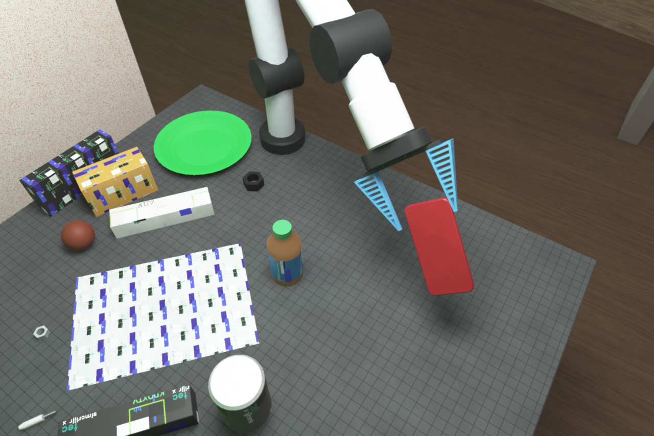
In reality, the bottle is 0.05 meters wide.
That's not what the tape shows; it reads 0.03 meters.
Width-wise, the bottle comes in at 0.03 meters.
